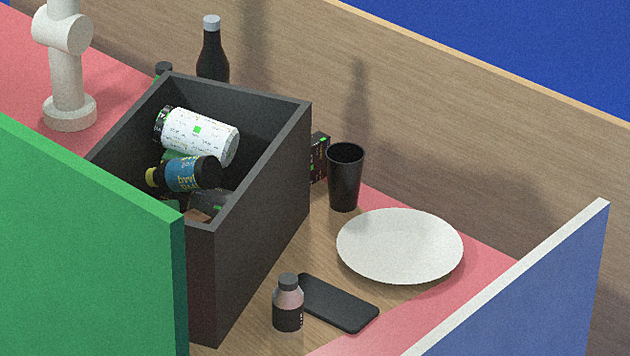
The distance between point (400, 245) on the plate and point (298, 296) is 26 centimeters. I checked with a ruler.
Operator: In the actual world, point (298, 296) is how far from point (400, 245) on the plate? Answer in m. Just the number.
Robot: 0.26
